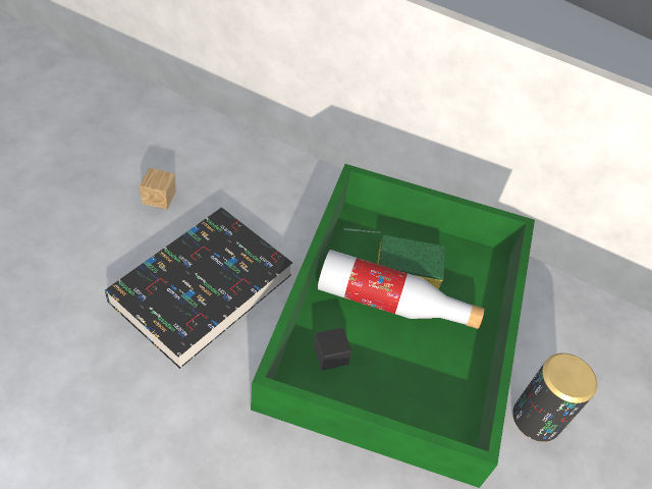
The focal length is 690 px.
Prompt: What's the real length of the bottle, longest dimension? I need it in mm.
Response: 231 millimetres

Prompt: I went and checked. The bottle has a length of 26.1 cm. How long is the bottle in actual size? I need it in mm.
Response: 261 millimetres

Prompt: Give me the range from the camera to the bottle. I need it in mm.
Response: 1078 millimetres

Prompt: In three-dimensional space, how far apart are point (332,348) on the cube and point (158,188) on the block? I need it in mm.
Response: 419 millimetres

